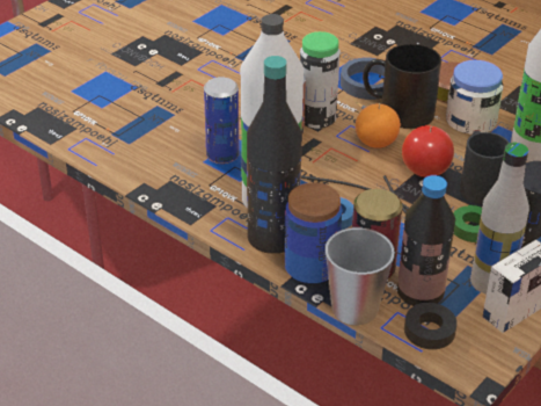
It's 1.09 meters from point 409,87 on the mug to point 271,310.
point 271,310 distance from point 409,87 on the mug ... 1.09 meters
